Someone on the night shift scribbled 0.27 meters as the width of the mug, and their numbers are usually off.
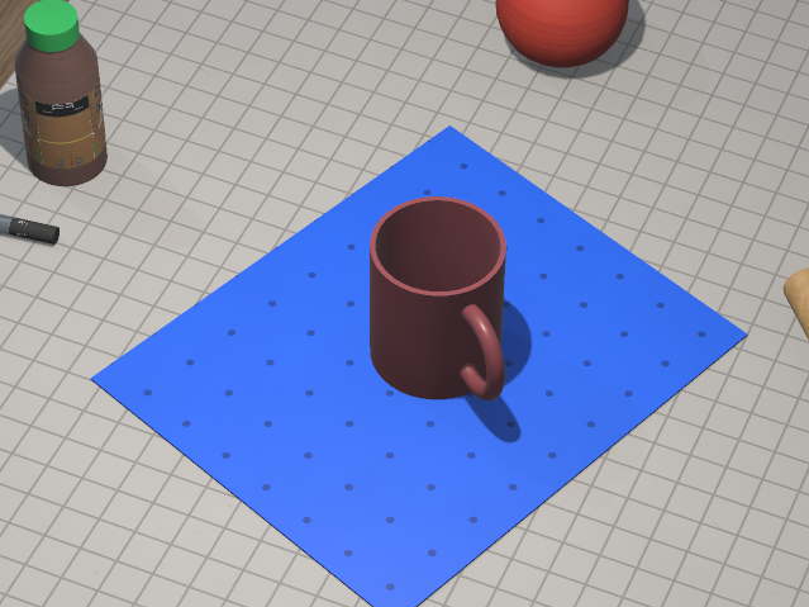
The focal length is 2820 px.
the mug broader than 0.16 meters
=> no
